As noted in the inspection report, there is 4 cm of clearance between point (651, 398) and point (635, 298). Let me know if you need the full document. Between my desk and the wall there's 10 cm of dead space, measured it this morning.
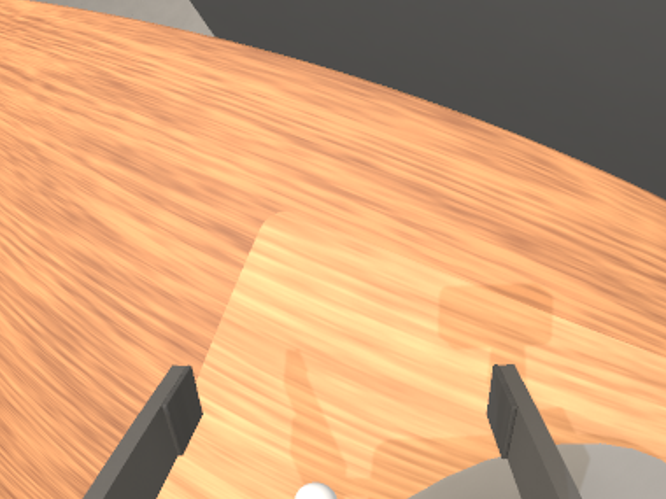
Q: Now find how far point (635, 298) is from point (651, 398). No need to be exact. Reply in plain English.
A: 4 cm
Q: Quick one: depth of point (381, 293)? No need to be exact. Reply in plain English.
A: The camera is 16 cm from point (381, 293).
